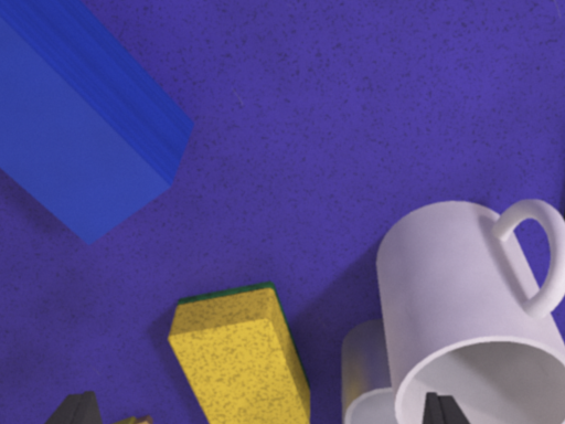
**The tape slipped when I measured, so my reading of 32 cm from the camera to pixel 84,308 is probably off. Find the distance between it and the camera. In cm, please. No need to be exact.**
43 cm

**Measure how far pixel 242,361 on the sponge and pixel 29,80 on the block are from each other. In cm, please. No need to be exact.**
21 cm

